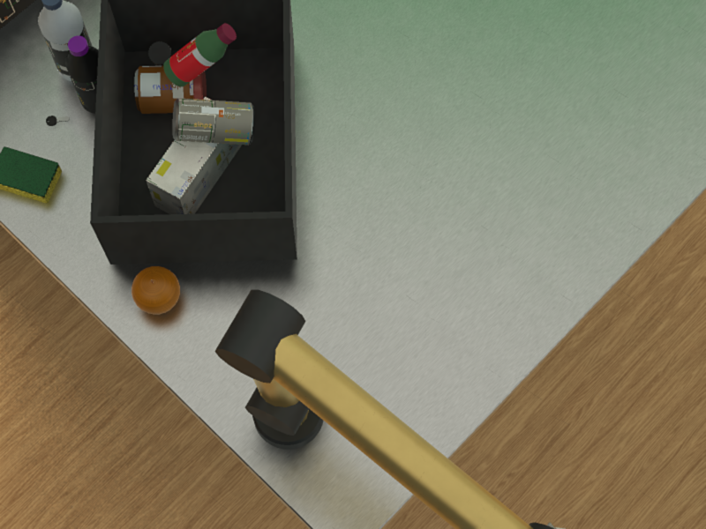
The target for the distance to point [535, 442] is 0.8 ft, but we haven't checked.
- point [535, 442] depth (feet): 9
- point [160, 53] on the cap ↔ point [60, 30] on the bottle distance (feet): 0.5
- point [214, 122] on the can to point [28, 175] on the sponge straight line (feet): 1.1
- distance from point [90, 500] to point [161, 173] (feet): 3.2
